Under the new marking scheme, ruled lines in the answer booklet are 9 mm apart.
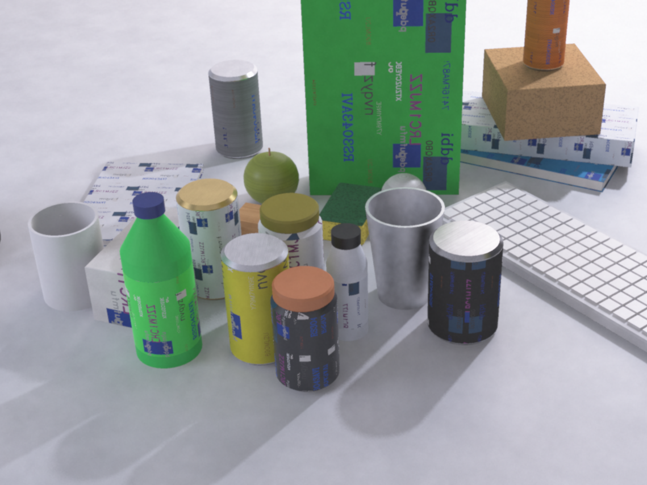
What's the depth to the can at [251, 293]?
about 1008 mm
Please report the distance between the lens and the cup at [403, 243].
about 1074 mm
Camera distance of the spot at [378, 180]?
about 1331 mm
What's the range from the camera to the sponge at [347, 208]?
about 1251 mm
